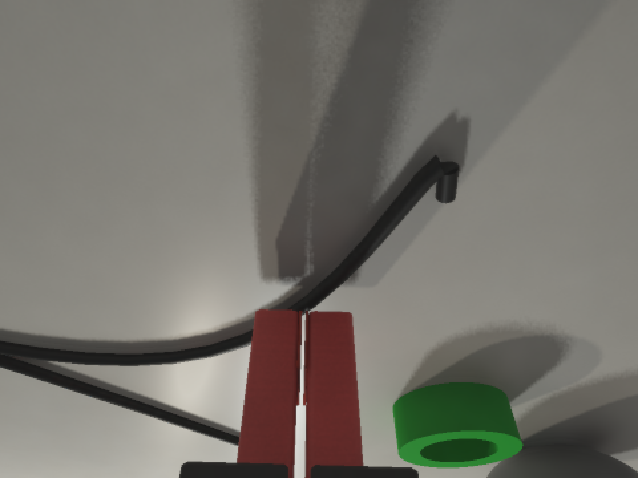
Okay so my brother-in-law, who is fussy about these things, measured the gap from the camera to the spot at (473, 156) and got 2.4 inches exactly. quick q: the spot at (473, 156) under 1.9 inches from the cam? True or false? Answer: False.
